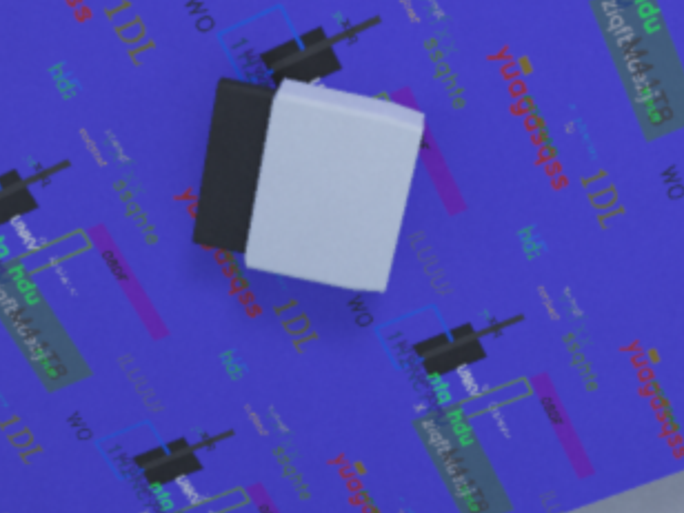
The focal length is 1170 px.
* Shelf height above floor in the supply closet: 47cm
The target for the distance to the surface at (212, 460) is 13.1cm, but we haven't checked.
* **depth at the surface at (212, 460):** 24.5cm.
